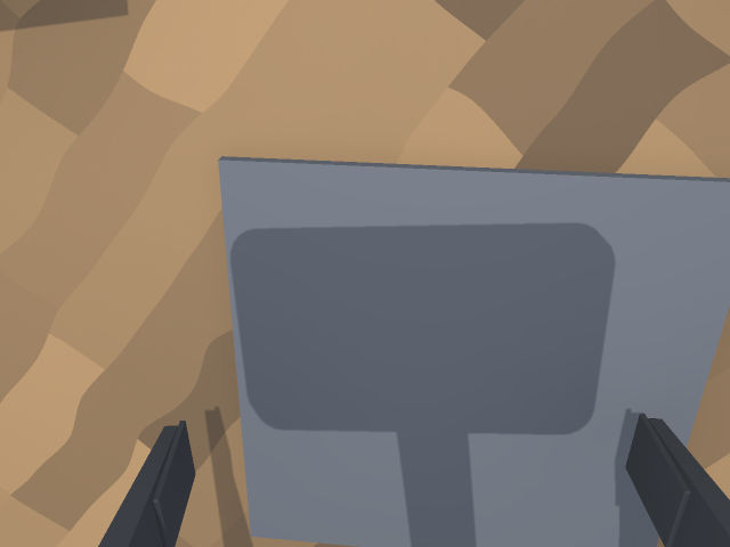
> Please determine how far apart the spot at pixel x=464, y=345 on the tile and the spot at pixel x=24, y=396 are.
10.1 cm.
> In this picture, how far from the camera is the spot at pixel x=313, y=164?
11.2 cm.
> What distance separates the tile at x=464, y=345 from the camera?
12.5 cm.
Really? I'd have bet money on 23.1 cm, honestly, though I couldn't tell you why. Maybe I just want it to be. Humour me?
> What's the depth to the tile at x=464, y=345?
12.5 cm.
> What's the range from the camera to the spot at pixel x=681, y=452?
10.9 cm.
